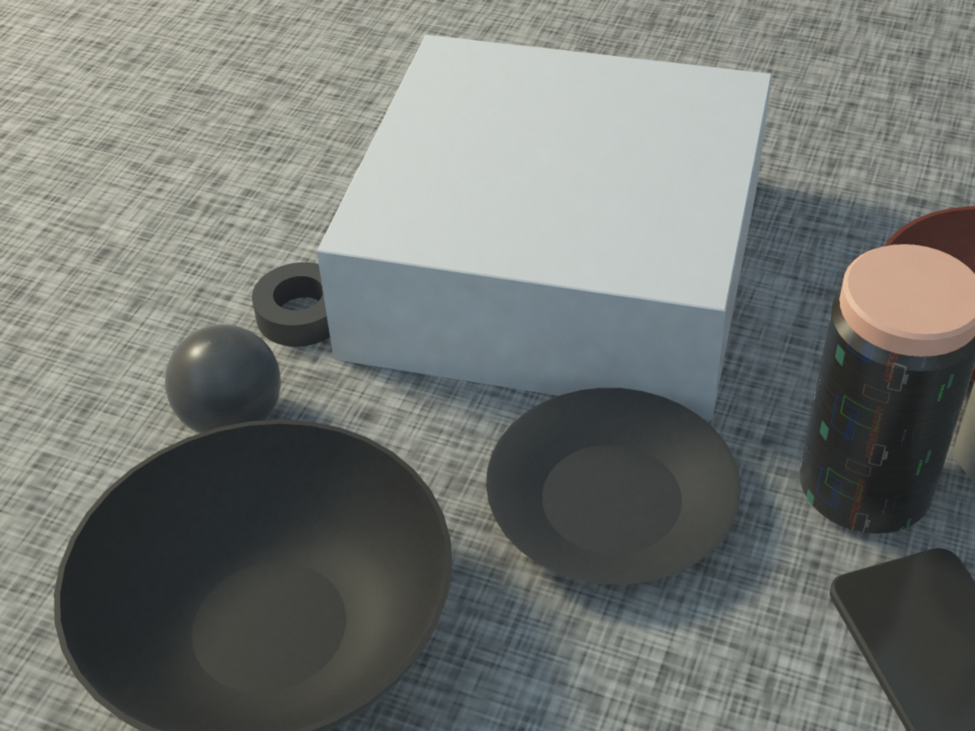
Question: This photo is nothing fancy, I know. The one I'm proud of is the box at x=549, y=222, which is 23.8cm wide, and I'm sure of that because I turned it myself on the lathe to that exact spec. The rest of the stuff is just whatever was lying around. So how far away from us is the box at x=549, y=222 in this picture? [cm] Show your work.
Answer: Actual size = 23.8 cm (from the question)
Edges: (351, 184), (744, 247)
Size in pixels = sqrt((744 - 351)^2 + (247 - 184)^2) = 398 px
Focal length: about 1410 px
Distance from the camera = focal length * actual size / size in pixels = 1410 * 23.8 / 398 = 84.3 cm
